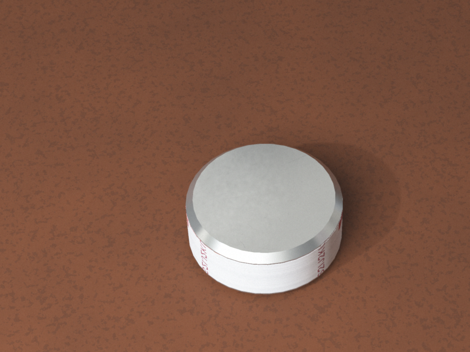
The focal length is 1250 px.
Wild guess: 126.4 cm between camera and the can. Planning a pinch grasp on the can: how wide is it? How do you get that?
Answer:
Distance: about 66.8 cm
Edge pixels: (187, 219), (342, 219)
Apparent size = 342 - 187 = 155 px
Real size = distance * apparent size / focal length = 66.8 * 155 / 1250 = 8.3 cm
